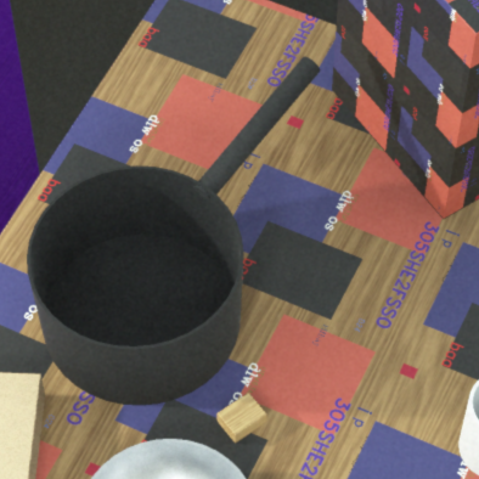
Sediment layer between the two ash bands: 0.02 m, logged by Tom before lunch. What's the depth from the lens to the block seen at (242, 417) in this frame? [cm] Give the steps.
True span ≈ 3.9 cm
Edge pixels: (225, 428), (259, 405)
Apparent span = √((259 - 225)² + (428 - 405)²) = 41 px
Focal length ≈ 1740 px
Depth = focal length · true span / apparent span = 1740 · 3.9 / 41 = 165.5 cm
